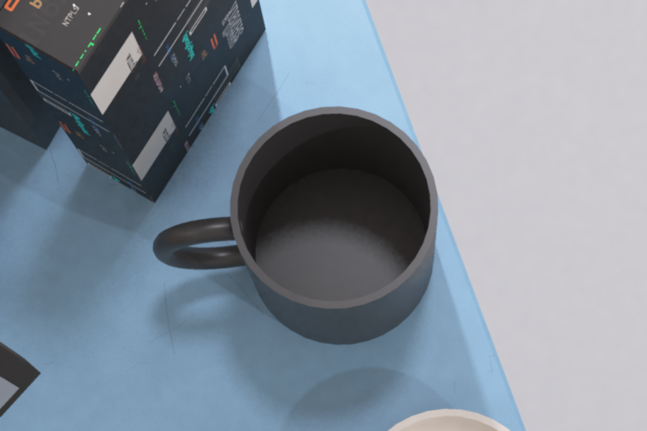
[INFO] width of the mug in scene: 9.6 cm
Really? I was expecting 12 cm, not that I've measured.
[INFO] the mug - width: 9.6 cm
